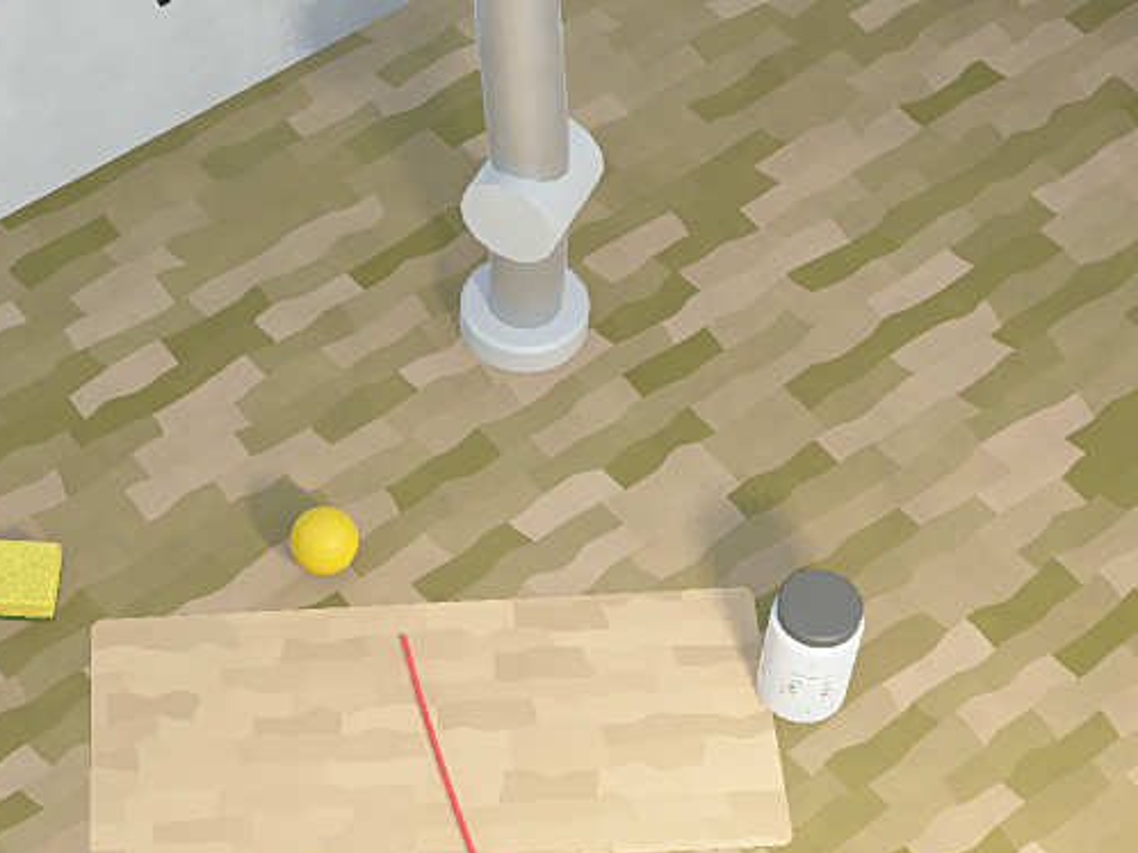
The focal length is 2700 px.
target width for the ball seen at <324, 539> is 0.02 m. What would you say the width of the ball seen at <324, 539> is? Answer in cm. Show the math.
Depth ~ 224.1 cm
Edges: (301, 517), (348, 563)
Span in the image = sqrt((348 - 301)**2 + (563 - 517)**2) = 66 px
Physical span = depth * span in the image / focal length = 224.1 * 66 / 2700 = 5.5 cm
